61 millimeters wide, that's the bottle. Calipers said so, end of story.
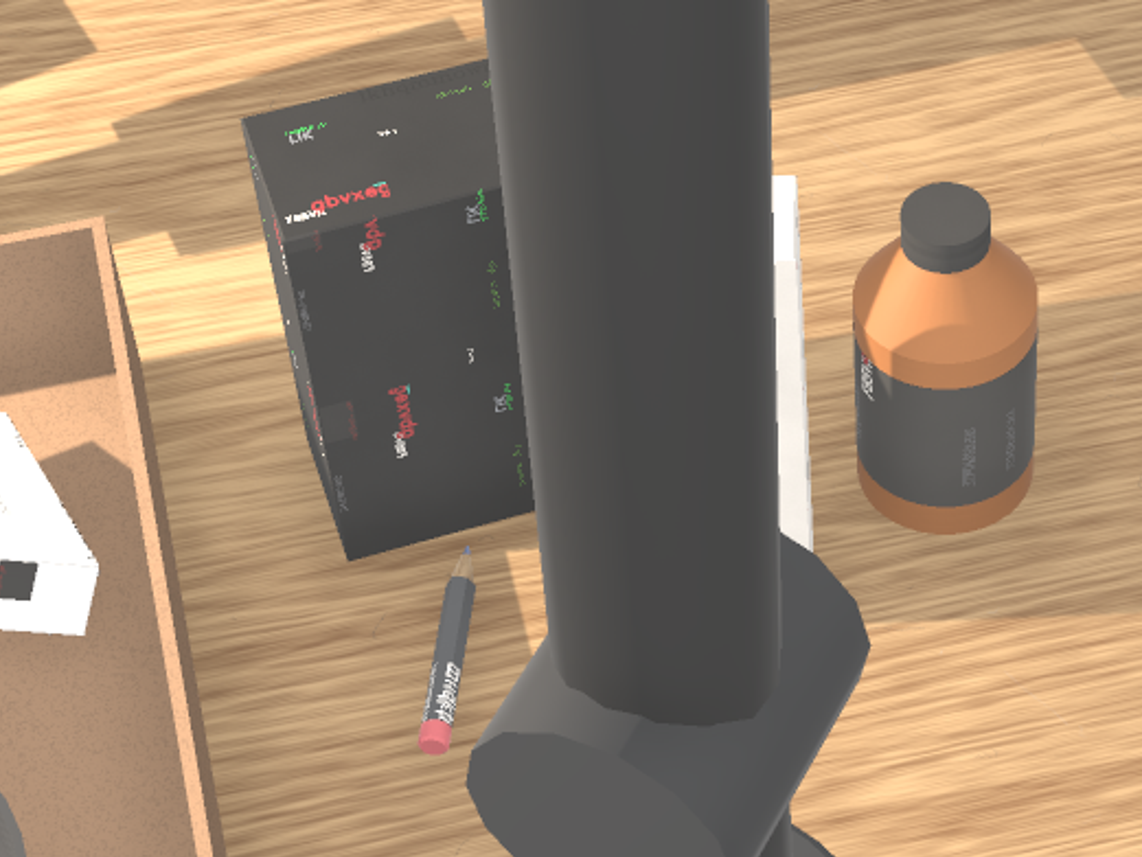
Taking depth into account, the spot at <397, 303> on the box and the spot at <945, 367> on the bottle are 182 millimeters apart.
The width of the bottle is 61 millimeters.
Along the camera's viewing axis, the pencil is 1187 millimeters out.
